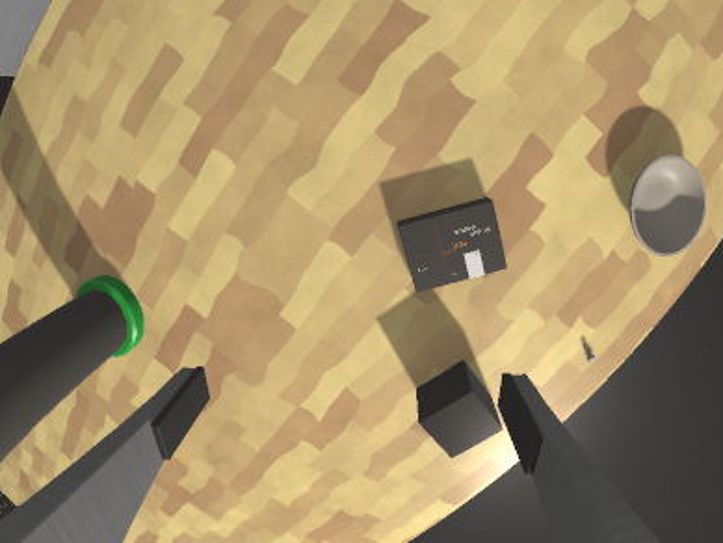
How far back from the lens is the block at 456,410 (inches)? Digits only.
13.2
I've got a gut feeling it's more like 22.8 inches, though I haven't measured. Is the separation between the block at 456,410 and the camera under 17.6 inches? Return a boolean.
true
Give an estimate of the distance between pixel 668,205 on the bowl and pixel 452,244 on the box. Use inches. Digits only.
8.8
